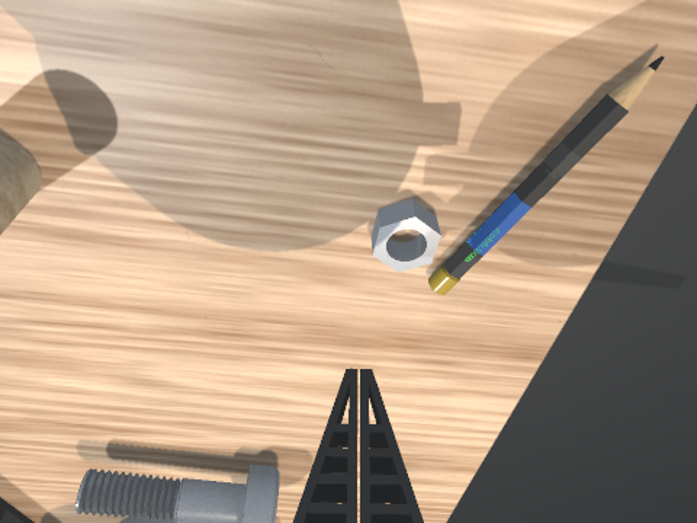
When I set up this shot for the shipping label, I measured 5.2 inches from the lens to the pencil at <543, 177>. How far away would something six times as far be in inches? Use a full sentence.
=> It works out to 31.2 inches.
